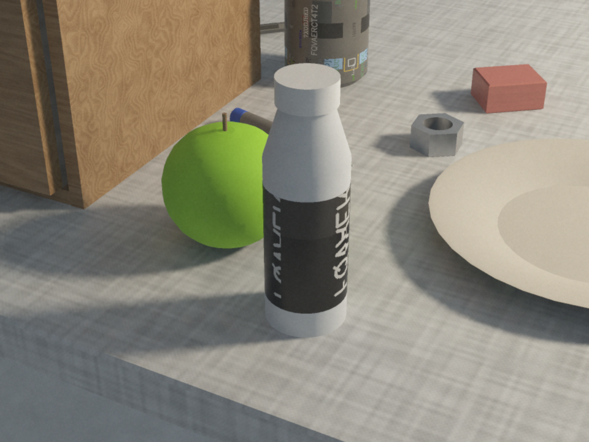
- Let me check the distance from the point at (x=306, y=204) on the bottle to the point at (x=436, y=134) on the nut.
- 8.8 inches.
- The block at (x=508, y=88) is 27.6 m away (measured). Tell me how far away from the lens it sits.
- About 27.6 inches, going by the photo. Is 27.6 m a typo?
